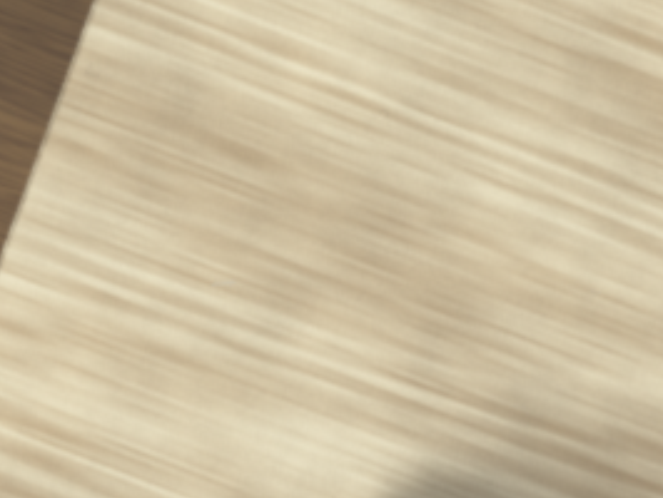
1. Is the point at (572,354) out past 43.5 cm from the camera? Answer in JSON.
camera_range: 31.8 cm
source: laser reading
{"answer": false}
